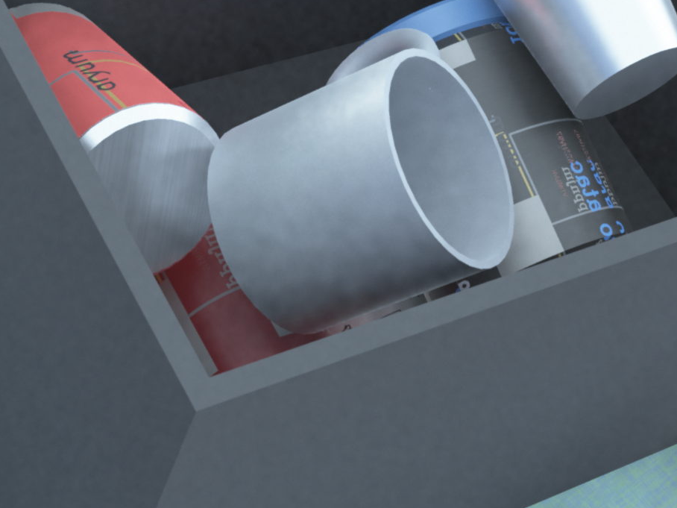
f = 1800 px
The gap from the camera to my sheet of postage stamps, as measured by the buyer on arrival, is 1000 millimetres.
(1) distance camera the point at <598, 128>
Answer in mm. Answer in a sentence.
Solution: The camera sees the point at <598, 128> at a depth of 906 millimetres.
